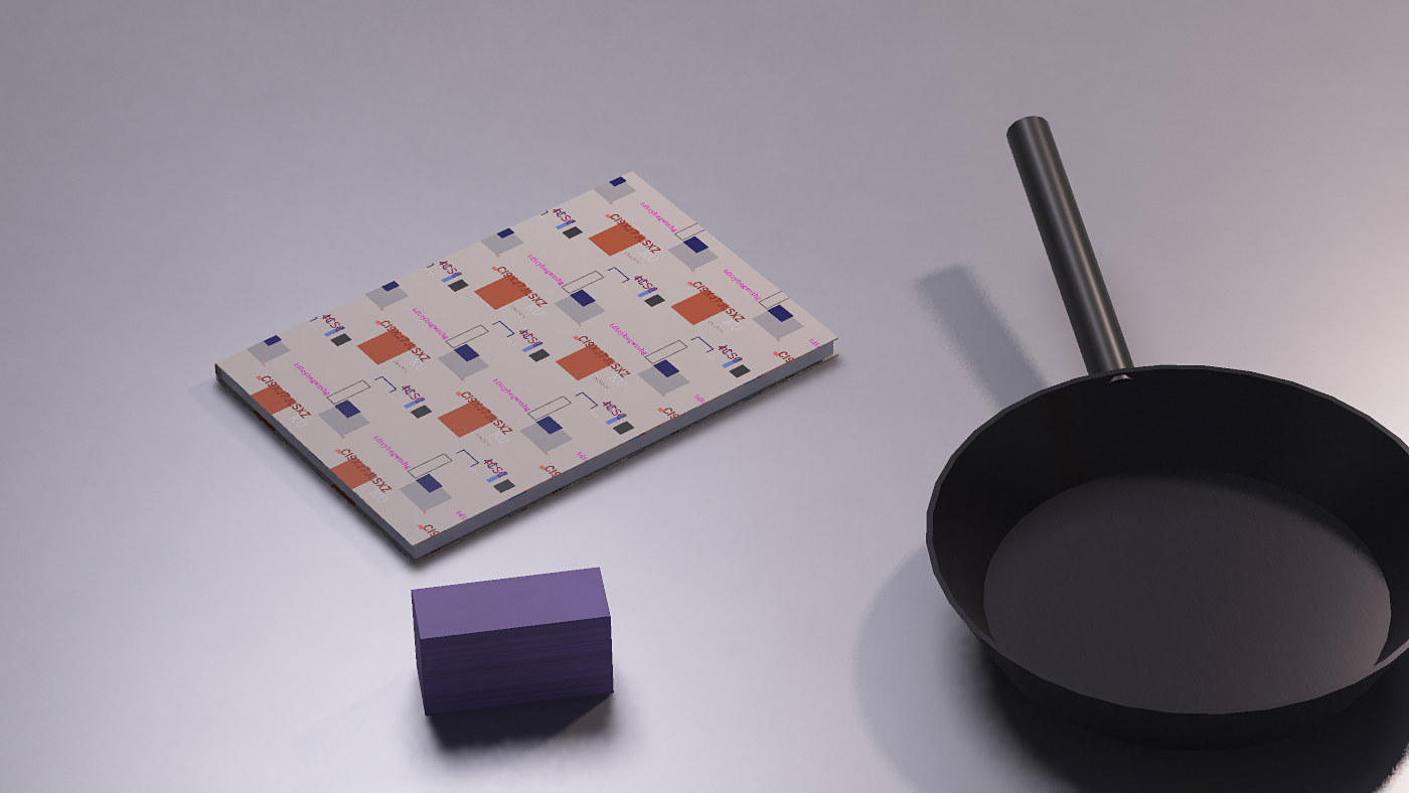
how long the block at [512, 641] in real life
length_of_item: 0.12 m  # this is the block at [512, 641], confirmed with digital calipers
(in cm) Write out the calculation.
Actual size = 12.0 cm (as stated)
So the length is 12.0 cm.
